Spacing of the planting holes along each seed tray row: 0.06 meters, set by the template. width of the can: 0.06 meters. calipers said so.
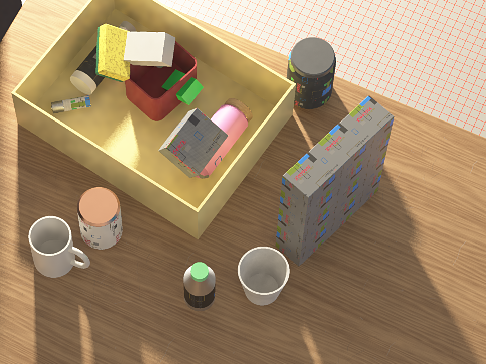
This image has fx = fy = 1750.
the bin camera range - 2.64 meters
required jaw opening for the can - 0.06 meters
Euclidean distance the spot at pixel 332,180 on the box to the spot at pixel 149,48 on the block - 0.38 meters
